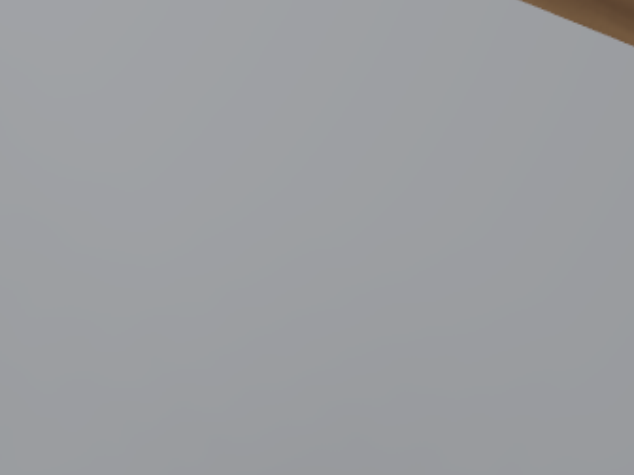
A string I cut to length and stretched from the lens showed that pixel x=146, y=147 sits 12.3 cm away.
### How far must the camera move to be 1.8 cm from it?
10.5 cm.

